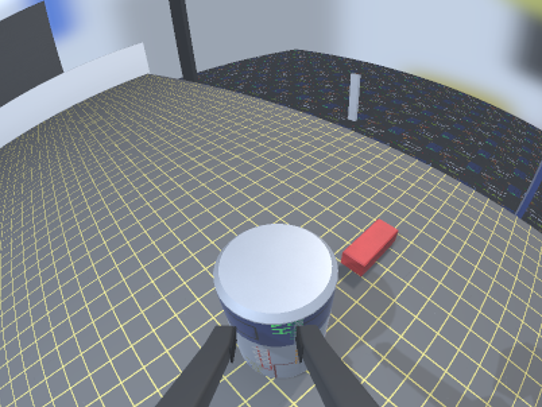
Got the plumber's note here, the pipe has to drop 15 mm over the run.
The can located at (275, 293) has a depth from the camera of 148 mm.
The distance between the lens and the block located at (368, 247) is 285 mm.
